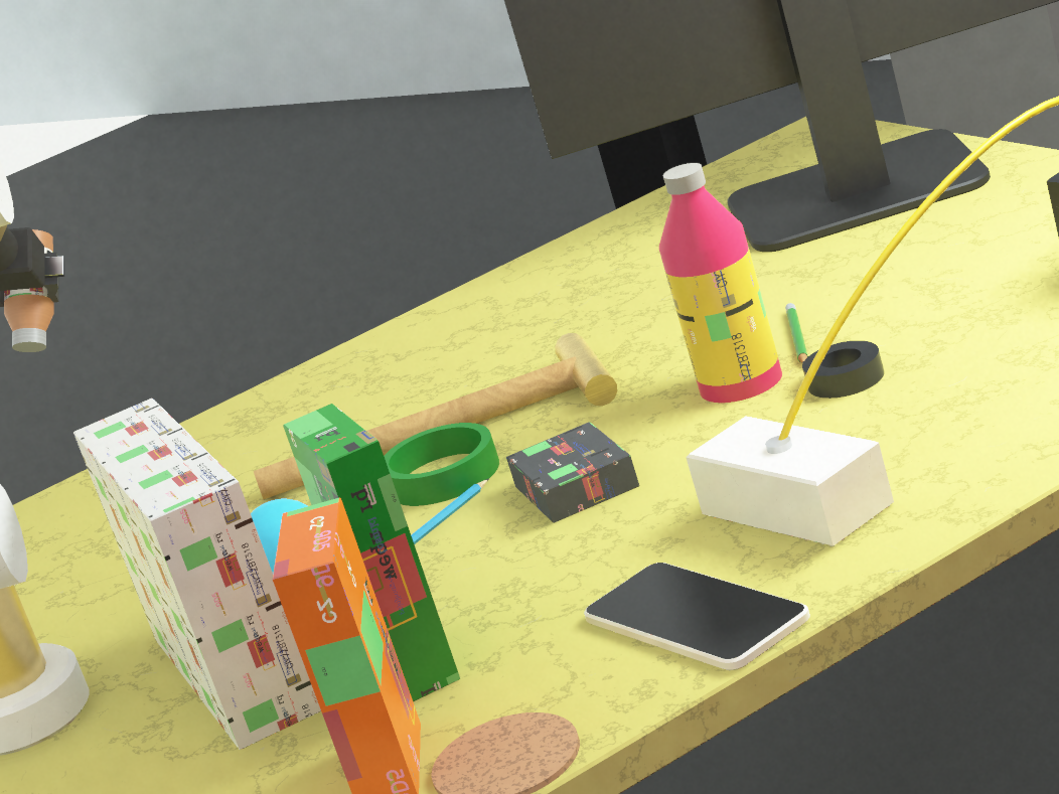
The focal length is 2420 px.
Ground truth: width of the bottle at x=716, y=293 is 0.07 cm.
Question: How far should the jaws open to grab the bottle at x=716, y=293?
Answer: I think there's been a mix-up: it looks like 0.07 metres, not 0.07 cm.

